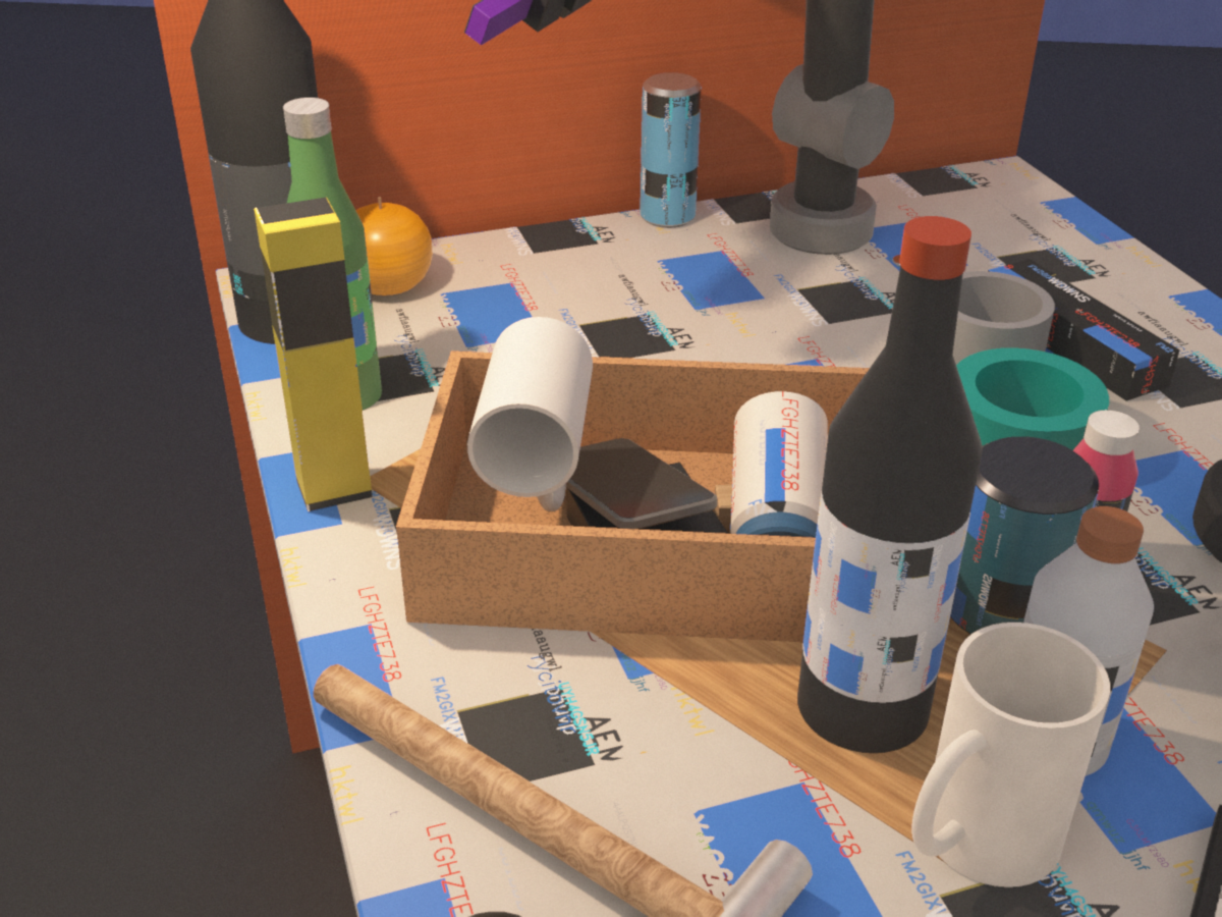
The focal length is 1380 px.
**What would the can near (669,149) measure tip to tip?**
14 cm.

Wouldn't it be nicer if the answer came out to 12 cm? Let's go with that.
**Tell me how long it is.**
14 cm.

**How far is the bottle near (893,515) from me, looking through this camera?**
67.2 cm.

